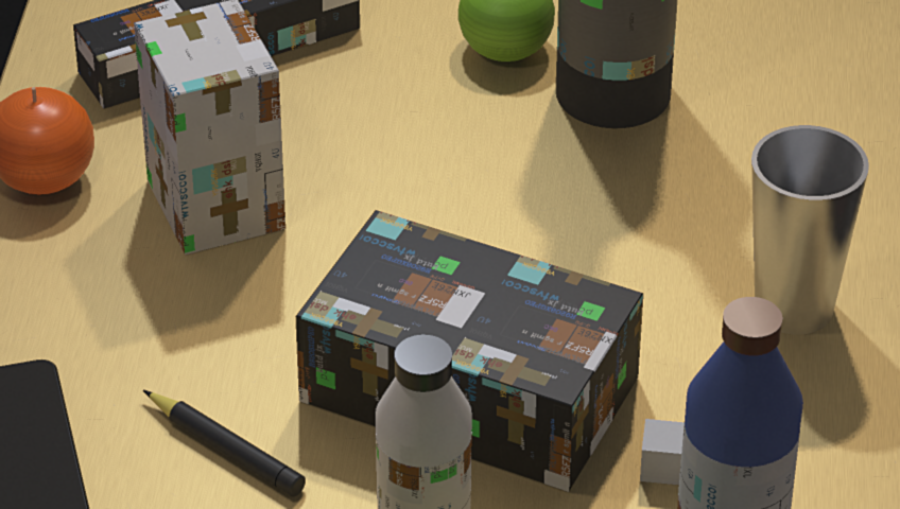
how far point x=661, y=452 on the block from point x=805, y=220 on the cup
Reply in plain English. Straight-line distance, point x=661, y=452 on the block to point x=805, y=220 on the cup: 0.16 metres.
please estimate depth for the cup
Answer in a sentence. The distance between the lens and the cup is 1.68 metres.
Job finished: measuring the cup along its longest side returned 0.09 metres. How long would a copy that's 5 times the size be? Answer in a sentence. That would be 0.45 metres.
